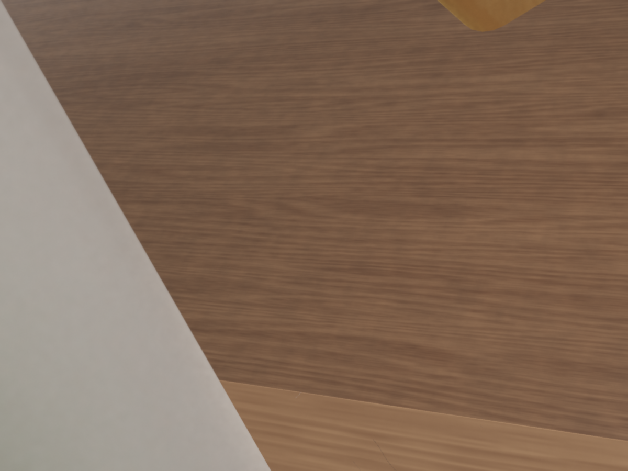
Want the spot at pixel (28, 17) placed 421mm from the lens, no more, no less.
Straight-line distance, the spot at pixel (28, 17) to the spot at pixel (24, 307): 3815mm.
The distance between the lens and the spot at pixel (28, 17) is 3672mm.
